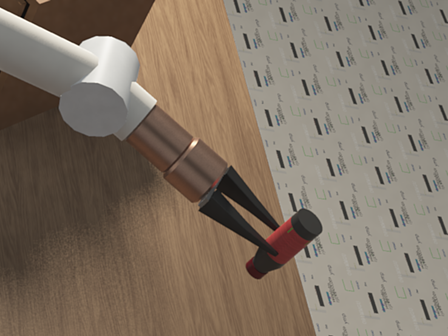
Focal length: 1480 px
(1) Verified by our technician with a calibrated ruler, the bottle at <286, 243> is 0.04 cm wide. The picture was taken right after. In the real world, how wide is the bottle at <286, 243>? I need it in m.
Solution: 0.04 cm can't be right. It looks like about 0.04 m.
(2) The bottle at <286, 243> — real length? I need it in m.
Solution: 0.12 m
